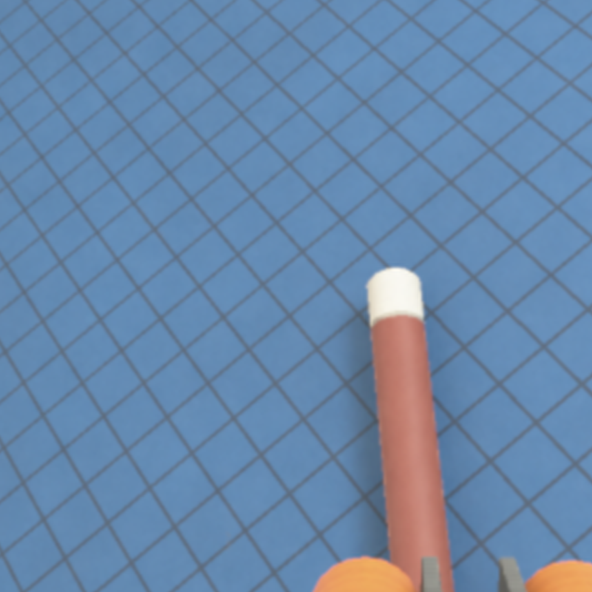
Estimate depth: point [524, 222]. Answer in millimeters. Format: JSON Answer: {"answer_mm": 219}
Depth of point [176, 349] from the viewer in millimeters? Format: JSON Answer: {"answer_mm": 237}
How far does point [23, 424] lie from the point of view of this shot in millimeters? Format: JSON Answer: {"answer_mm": 243}
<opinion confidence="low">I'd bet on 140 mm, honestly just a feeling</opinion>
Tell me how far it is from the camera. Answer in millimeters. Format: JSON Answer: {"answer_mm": 243}
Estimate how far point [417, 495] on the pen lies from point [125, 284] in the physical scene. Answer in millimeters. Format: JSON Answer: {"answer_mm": 94}
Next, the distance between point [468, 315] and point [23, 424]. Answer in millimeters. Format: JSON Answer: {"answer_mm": 100}
